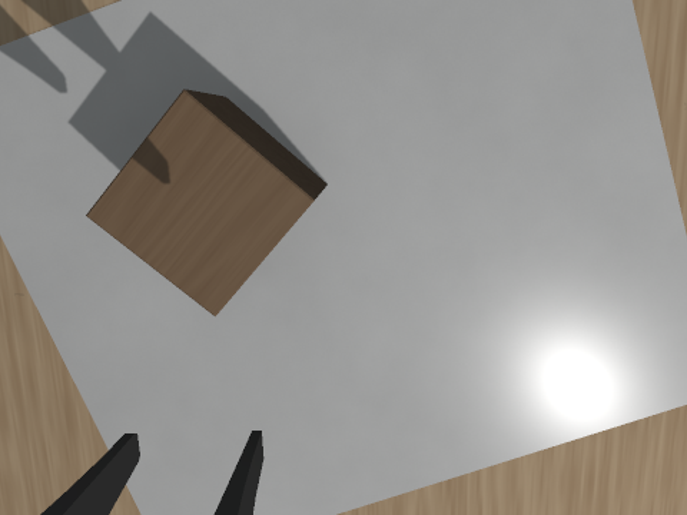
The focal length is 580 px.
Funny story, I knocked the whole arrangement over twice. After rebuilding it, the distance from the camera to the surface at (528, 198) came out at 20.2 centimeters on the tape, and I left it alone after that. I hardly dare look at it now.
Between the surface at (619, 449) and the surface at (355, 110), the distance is 16.5 centimeters.
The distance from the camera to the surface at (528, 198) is 20.2 centimeters.
